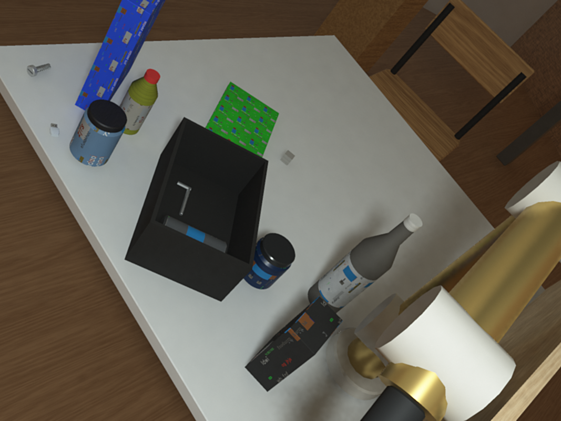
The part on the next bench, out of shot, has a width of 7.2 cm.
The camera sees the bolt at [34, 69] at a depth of 126.5 cm.
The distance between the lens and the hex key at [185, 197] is 129.6 cm.
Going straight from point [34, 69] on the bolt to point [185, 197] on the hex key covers 40 cm.
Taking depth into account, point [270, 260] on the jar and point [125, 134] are 42 cm apart.
